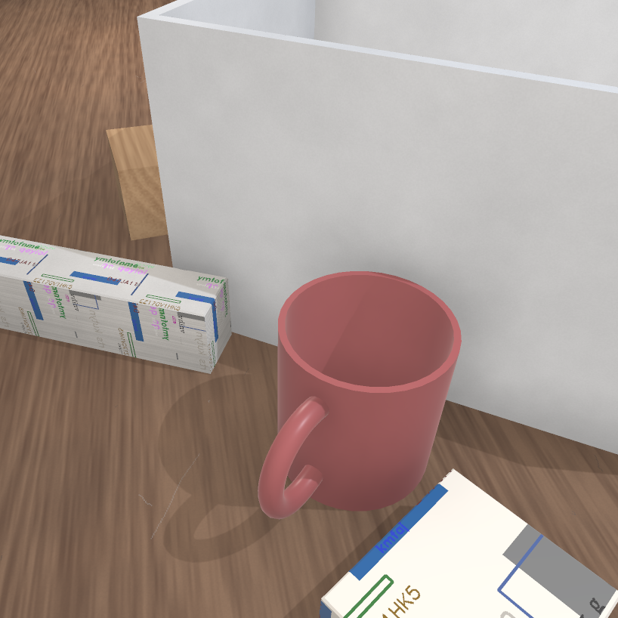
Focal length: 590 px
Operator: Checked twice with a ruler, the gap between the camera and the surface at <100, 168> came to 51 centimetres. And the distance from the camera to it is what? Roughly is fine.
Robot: 51 centimetres
